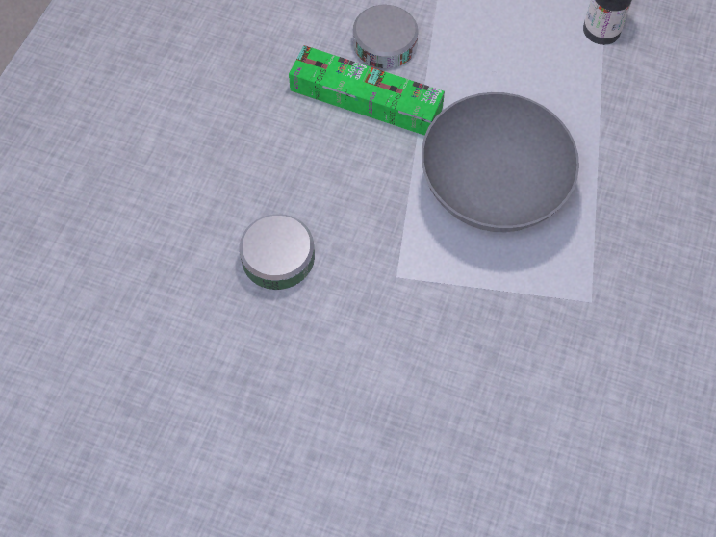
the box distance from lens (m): 1.3
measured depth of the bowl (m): 1.3
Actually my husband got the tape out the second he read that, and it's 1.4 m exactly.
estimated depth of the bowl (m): 1.4
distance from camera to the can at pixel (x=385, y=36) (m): 1.4
